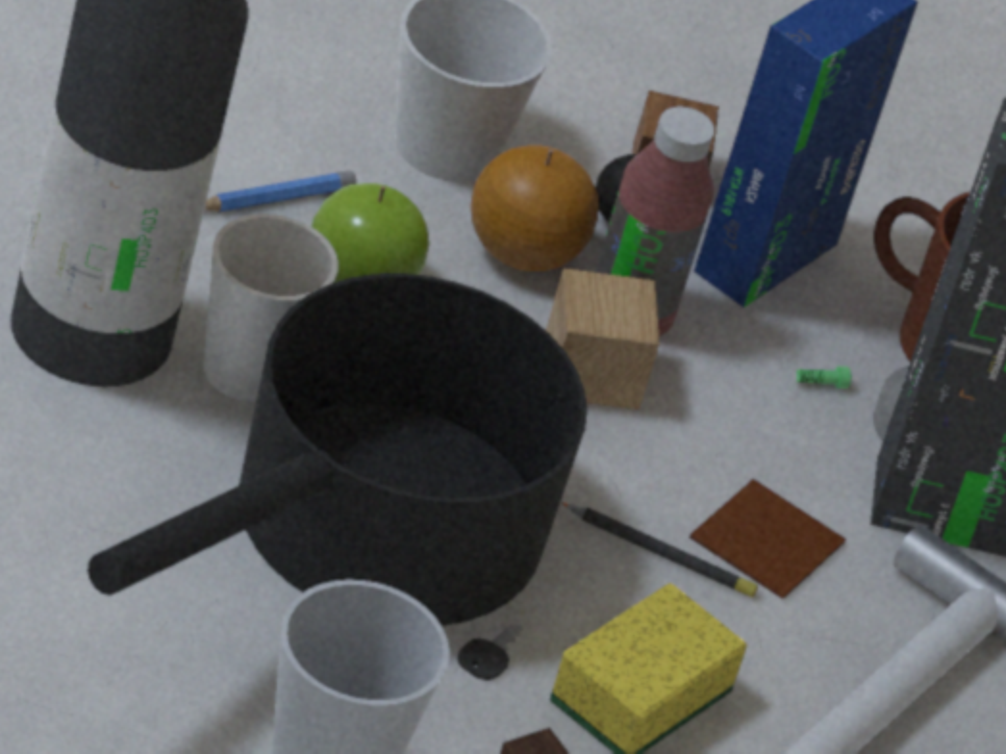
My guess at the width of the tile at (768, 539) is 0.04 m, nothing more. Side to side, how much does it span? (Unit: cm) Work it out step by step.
Depth ~ 304.7 cm
Opposite edges: (721, 508), (814, 569)
Size in pixels = sqrt((814 - 721)**2 + (569 - 508)**2) = 111 px
Focal length ~ 5670 px
Physical size = depth * size in pixels / focal length = 304.7 * 111 / 5670 = 6.0 cm
